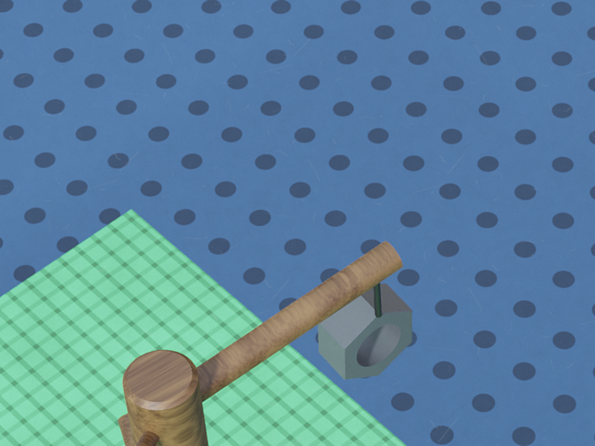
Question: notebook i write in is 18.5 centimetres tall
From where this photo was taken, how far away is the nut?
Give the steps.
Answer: Real span ≈ 3.7 cm
Endpoints: (331, 365), (402, 300)
Span in the image = √((402 - 331)² + (365 - 300)²) = 96 px
Focal length ≈ 2460 px
Depth = focal length × real span / span in the image = 2460 × 3.7 / 96 = 94.8 cm
